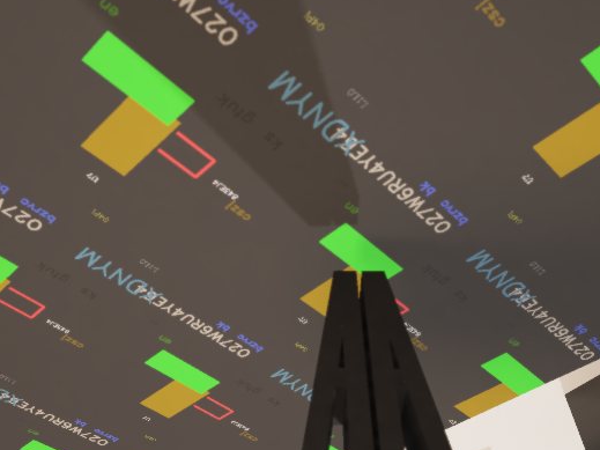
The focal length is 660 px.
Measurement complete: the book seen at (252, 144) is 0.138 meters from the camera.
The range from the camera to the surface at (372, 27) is 0.121 meters.
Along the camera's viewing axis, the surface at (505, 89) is 0.131 meters out.
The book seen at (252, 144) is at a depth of 0.138 meters.
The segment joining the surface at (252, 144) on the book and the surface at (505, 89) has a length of 0.051 meters.
